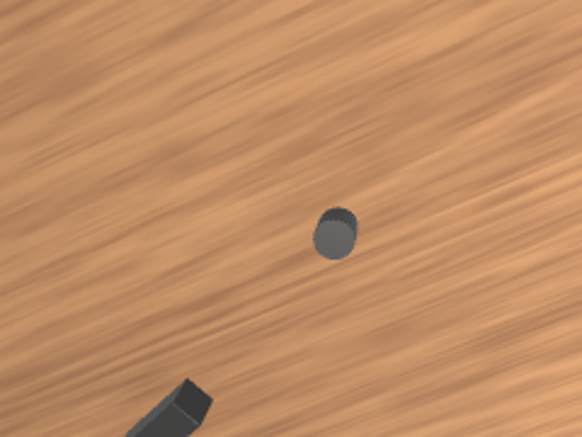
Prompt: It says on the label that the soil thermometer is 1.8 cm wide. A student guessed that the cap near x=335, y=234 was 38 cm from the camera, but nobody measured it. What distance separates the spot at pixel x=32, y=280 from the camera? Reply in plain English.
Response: 38.4 cm.

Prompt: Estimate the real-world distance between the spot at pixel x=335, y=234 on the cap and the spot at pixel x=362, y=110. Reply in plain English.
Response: Estimated: 6.1 cm.

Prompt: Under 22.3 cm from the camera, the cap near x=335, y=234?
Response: nope

